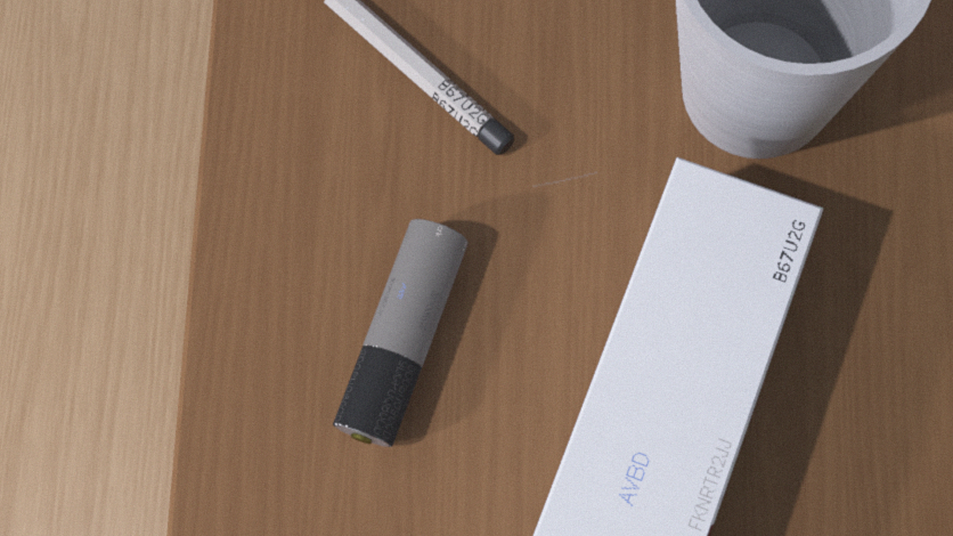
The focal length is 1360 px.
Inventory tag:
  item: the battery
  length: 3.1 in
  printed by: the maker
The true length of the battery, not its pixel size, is 3.1 in.
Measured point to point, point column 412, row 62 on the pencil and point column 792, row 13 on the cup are 5.5 in apart.
